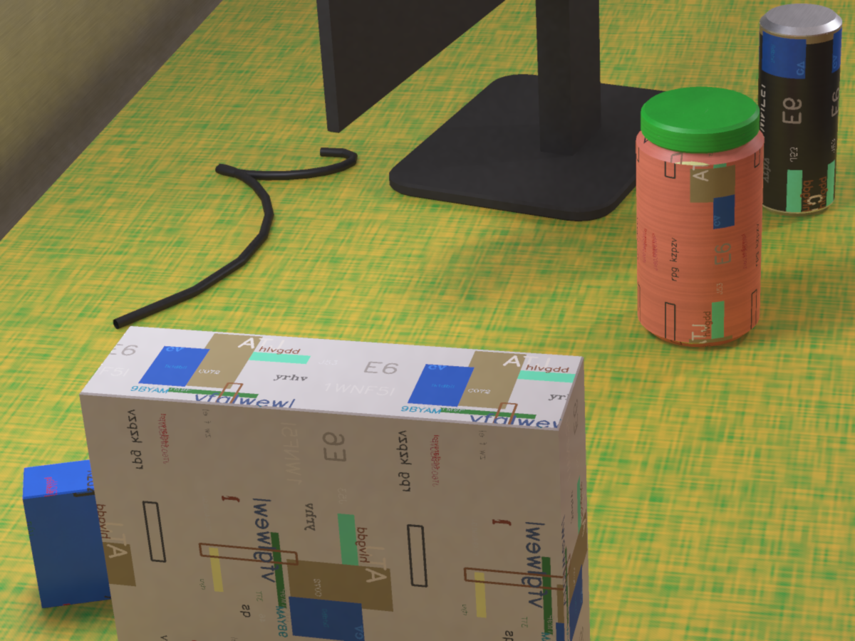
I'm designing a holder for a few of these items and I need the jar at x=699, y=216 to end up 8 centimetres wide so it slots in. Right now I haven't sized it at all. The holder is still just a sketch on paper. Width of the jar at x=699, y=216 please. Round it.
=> 7 centimetres.
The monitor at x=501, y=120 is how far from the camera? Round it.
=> 152 centimetres.
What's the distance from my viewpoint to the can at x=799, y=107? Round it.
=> 133 centimetres.
